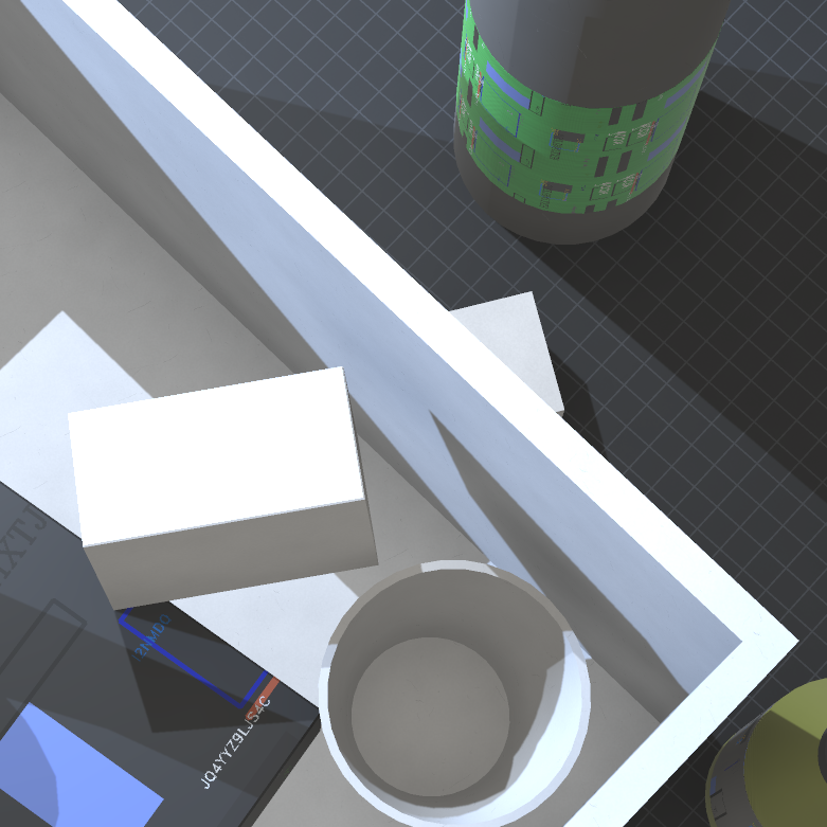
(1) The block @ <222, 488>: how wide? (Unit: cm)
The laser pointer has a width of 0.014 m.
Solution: 9.1 centimeters
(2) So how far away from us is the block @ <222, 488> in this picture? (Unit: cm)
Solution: 81.4 centimeters
